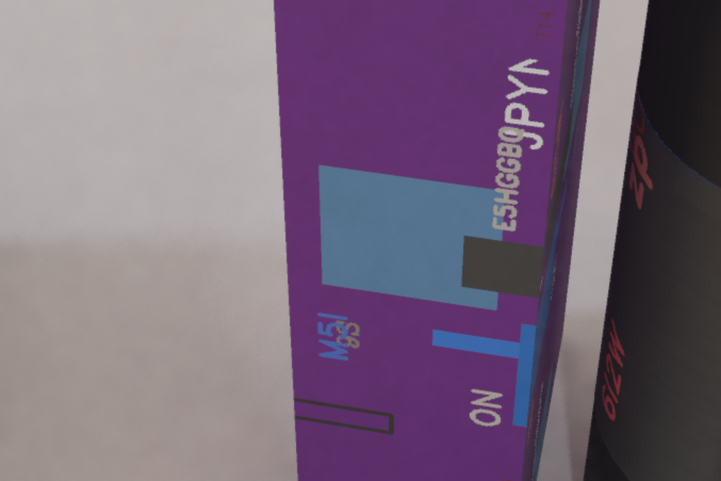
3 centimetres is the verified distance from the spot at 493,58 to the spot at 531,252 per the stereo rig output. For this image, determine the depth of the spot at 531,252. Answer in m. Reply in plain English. The spot at 531,252 has a depth from the camera of 0.207 m.
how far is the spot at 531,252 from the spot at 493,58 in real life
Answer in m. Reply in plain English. The Euclidean distance from the spot at 493,58 to the spot at 531,252 measures 0.03 m.
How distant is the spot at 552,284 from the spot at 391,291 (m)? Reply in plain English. Between the spot at 391,291 and the spot at 552,284, the distance is 0.037 m.
